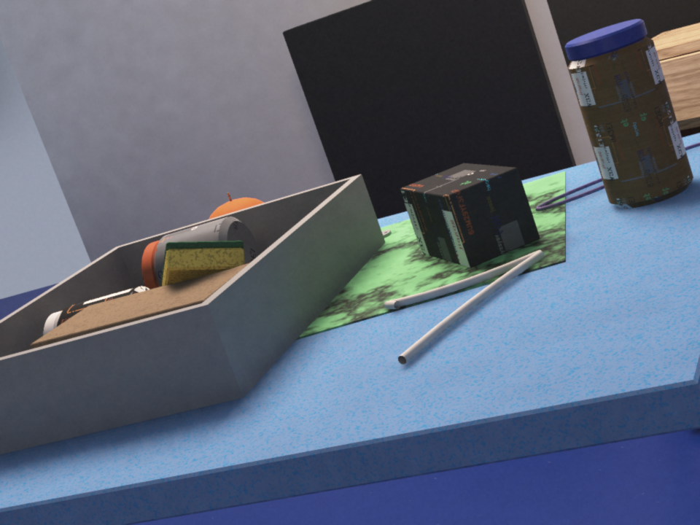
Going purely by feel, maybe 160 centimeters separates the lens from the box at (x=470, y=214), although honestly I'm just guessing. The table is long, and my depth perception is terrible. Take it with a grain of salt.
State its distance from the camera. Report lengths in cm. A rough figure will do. Around 106 centimeters
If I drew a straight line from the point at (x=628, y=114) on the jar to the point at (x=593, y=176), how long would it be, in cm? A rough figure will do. Around 21 centimeters
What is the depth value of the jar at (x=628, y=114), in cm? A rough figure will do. Around 105 centimeters
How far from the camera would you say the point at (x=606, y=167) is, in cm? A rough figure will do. Around 108 centimeters
